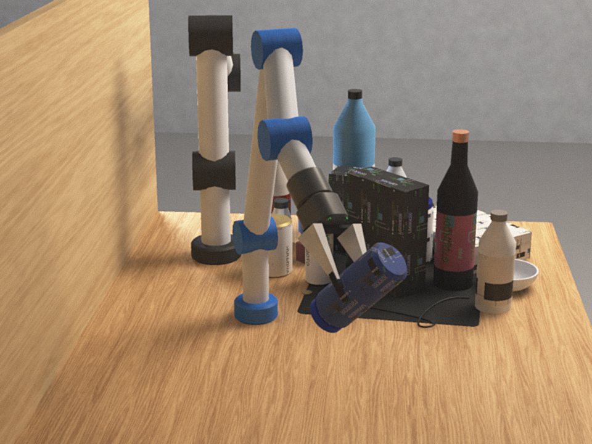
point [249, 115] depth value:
5.8 m.
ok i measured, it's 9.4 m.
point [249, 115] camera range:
9.4 m.
